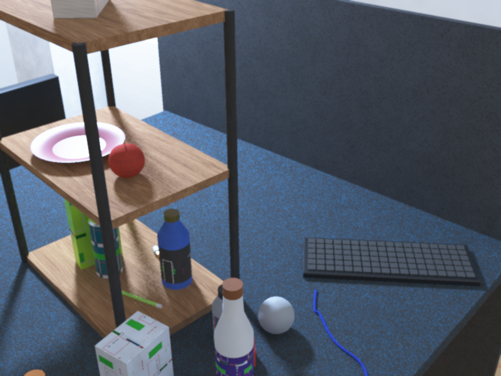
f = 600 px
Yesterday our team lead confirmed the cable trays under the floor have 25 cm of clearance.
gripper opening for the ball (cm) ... 6.4
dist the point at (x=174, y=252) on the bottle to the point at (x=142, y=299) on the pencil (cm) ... 11.2
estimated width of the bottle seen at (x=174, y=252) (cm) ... 6
